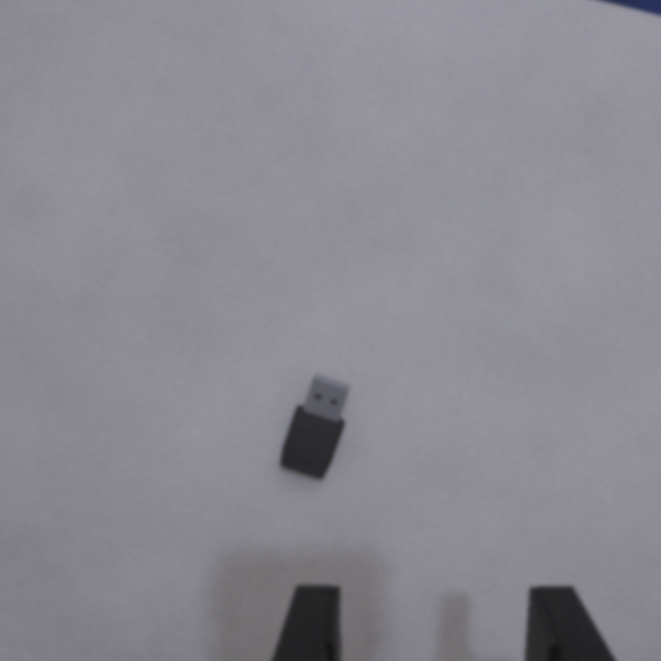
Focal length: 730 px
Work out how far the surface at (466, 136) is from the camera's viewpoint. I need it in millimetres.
approx. 211 millimetres
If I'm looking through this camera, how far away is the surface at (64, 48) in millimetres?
approx. 217 millimetres
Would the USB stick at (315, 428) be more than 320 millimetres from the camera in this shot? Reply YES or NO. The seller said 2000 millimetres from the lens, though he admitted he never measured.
NO
